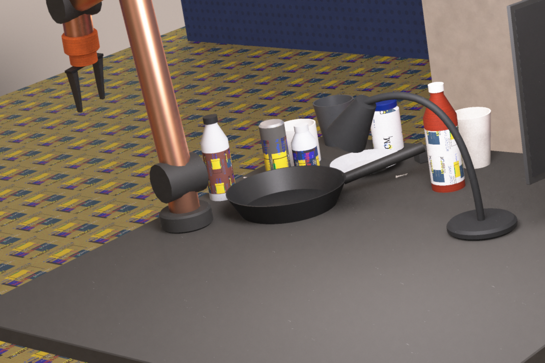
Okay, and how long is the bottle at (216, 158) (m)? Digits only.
0.18
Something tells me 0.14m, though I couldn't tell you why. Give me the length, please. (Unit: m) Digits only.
0.18
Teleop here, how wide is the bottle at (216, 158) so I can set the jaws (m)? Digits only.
0.06
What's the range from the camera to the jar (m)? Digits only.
3.28
